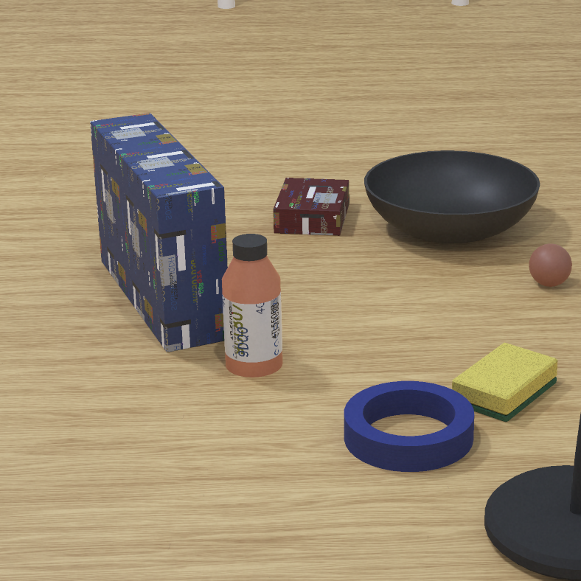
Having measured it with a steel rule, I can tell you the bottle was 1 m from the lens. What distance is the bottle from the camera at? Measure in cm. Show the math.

Distance = 100.0 cm (from the question)
There's nothing to calculate: the depth is 100.0 cm.
